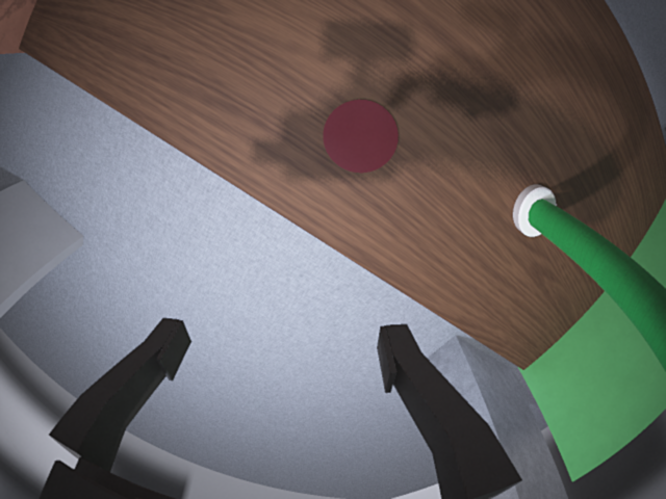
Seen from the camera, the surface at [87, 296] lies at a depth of 127 cm.
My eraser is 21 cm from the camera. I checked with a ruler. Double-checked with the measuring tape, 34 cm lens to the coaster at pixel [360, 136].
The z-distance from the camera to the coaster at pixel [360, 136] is 34 cm.
